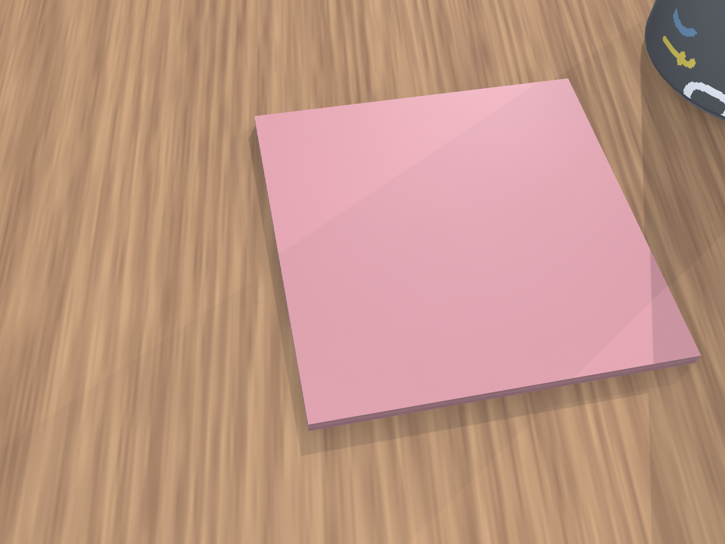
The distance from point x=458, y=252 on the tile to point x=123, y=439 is 9.2 cm.
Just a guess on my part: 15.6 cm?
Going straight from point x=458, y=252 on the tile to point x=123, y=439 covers 9.2 cm.
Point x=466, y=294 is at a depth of 19.6 cm.
